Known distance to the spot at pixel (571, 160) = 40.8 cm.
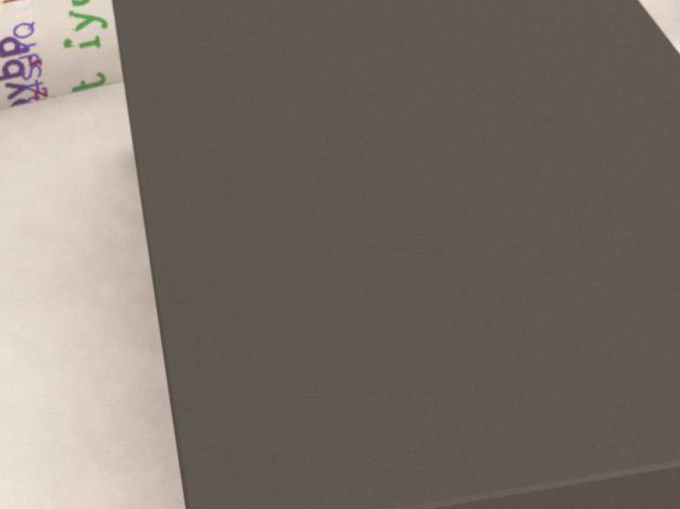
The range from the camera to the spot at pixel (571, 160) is 40.8 cm.
